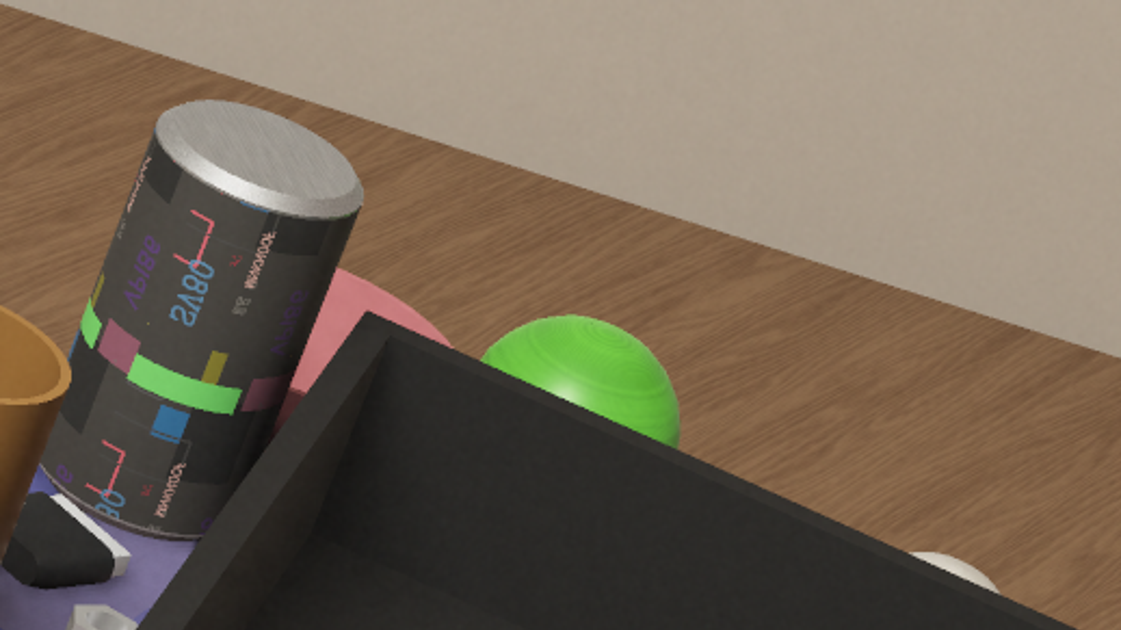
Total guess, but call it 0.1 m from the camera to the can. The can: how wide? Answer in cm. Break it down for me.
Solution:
Depth ≈ 207.2 cm
Edges: (98, 282), (297, 361)
Size in the image = √((297 - 98)² + (361 - 282)²) = 214 px
Focal length ≈ 6860 px
Physical size = depth × size in the image / focal length = 207.2 × 214 / 6860 = 6.5 cm
